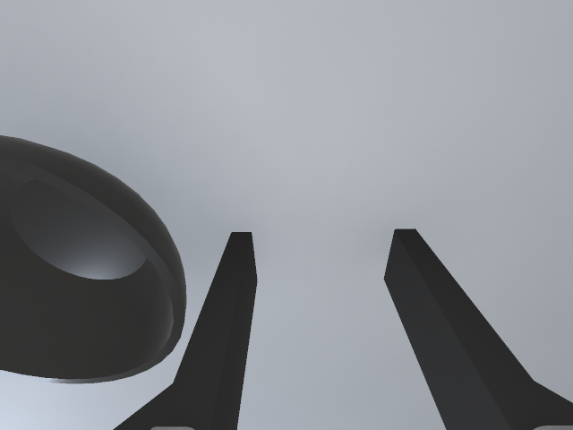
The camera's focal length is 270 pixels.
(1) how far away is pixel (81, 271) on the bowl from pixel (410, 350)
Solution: 6.2 in.
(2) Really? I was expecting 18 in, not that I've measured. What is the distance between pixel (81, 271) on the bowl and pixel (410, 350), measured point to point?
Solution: 6.2 in.
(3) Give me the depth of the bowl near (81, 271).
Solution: 4 in.
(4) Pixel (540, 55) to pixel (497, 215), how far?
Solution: 2 in.
